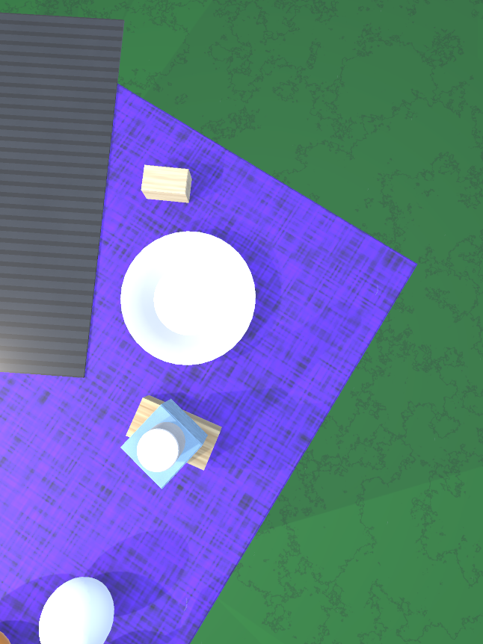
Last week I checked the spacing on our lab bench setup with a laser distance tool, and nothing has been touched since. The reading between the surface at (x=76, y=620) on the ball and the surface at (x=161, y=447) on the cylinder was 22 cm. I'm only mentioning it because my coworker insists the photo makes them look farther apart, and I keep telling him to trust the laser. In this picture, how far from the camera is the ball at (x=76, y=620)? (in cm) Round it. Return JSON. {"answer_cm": 46}
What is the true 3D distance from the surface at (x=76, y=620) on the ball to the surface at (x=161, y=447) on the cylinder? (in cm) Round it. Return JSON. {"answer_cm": 22}
